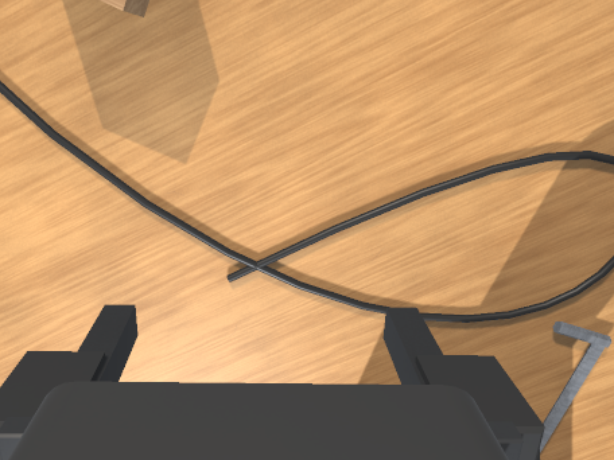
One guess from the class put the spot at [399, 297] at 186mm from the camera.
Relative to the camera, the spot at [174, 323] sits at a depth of 234mm.
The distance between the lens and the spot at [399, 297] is 239mm.
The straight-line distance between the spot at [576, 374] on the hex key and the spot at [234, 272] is 160mm.
